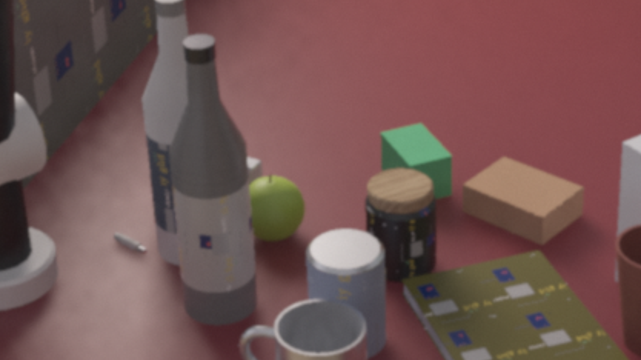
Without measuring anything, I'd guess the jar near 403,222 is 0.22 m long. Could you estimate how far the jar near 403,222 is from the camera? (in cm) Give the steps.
Actual size ~ 11.5 cm
Edges: (401, 170), (401, 282)
Size in pixels = 282 - 170 = 112 px
Focal length ~ 1530 px
Distance from the camera = focal length * actual size / size in pixels = 1530 * 11.5 / 112 = 157.1 cm
